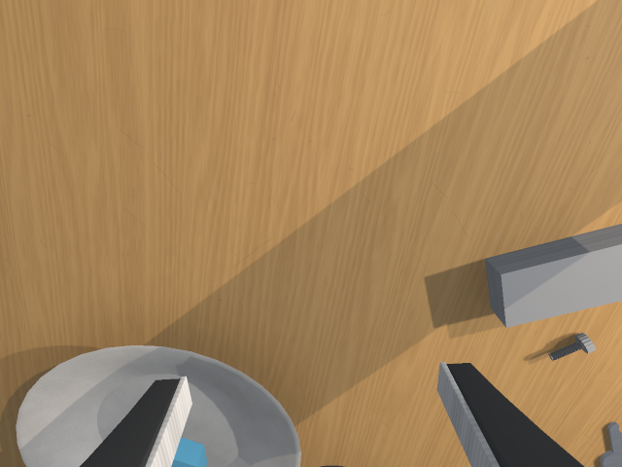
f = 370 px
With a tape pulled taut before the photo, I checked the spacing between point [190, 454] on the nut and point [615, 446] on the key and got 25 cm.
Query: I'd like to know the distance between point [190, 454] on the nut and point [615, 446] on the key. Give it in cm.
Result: 25 centimeters
